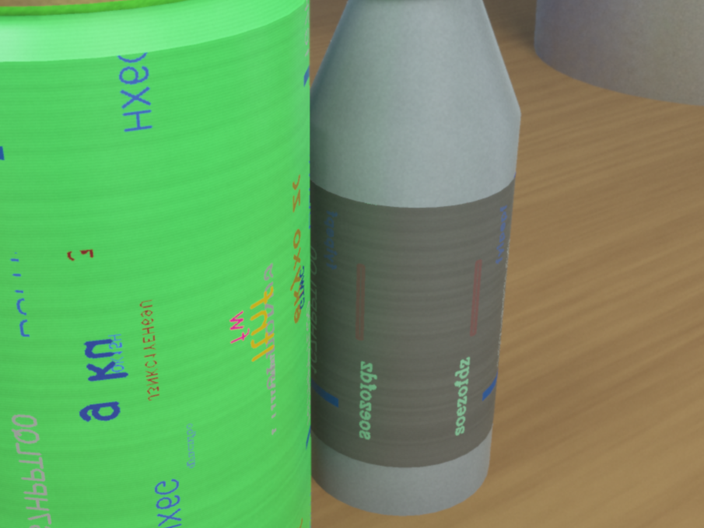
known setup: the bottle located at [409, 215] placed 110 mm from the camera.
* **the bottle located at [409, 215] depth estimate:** 110 mm
